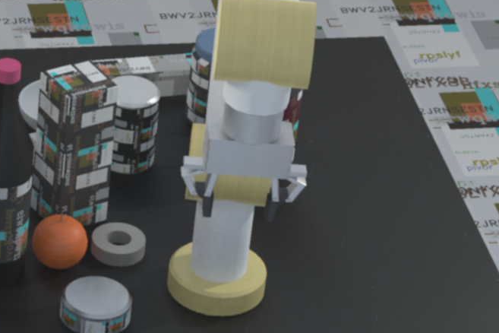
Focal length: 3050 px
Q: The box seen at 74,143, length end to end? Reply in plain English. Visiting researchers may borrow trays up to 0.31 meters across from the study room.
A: Estimated 0.19 meters.
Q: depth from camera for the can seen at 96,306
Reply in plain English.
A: I'd estimate 3.66 meters.
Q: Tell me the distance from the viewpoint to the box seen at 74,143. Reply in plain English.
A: About 3.77 meters from the camera.
